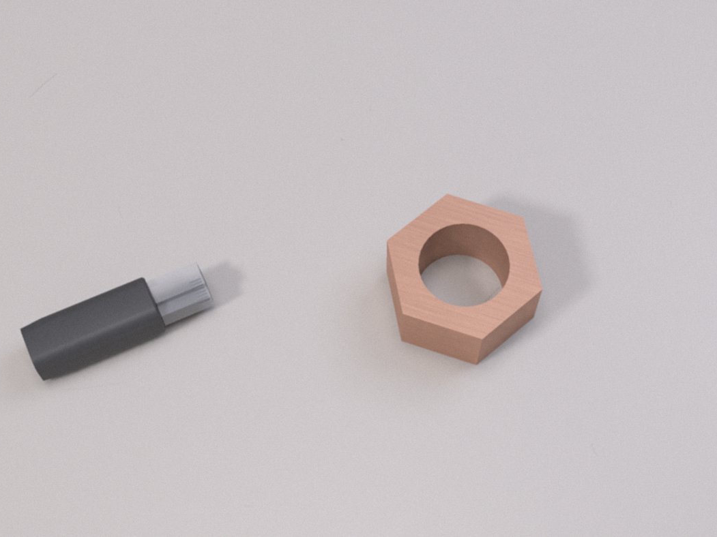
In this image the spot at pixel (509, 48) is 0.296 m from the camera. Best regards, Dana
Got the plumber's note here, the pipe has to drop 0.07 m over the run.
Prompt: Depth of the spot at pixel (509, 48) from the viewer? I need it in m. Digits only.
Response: 0.296

